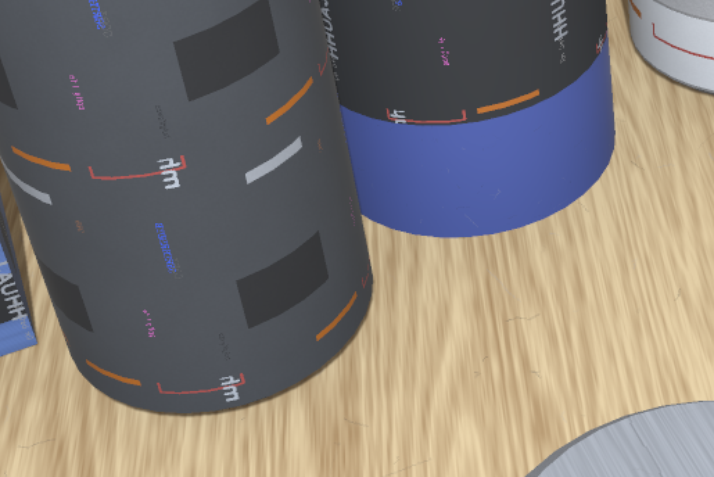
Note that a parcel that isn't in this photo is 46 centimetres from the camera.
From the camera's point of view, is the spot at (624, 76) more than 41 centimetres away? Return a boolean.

true

